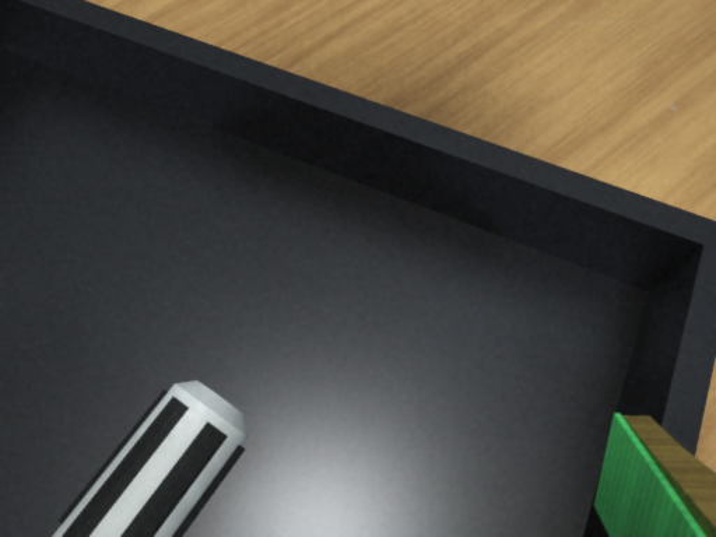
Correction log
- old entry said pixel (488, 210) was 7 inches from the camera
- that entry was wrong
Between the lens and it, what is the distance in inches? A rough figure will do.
roughly 6 inches
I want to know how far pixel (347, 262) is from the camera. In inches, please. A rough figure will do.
roughly 6 inches
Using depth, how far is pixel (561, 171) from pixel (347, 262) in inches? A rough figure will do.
roughly 2 inches
